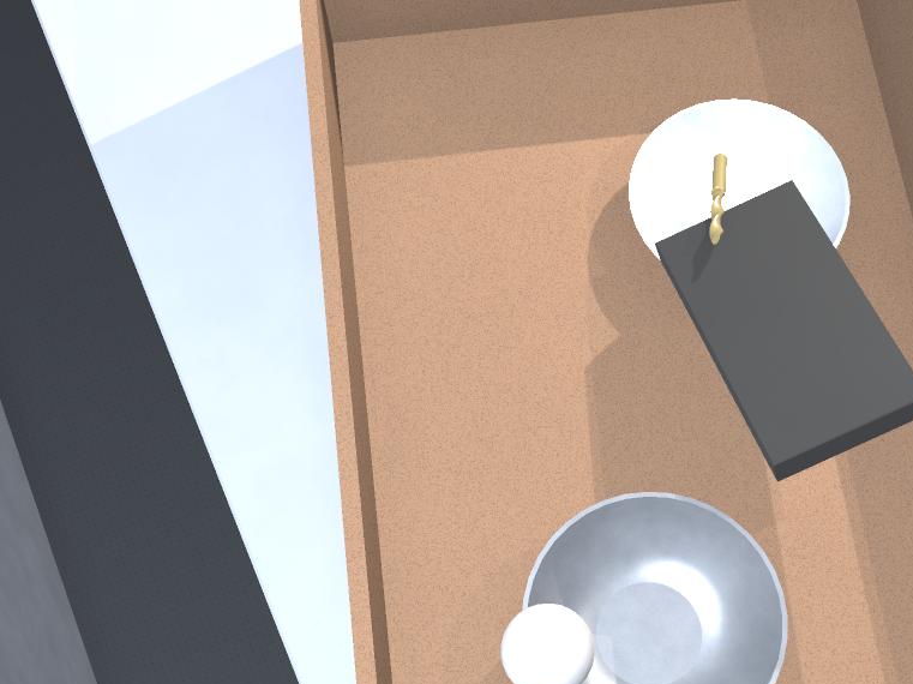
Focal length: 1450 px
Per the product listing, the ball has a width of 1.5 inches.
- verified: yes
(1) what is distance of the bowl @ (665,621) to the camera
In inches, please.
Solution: The depth is 26.4 inches.
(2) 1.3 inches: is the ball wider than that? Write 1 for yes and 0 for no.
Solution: 1
